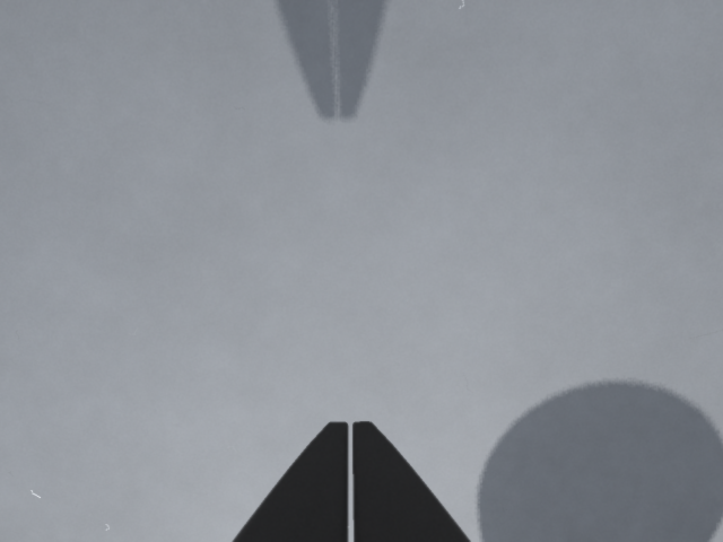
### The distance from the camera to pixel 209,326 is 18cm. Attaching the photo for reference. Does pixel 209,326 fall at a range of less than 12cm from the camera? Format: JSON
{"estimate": false}

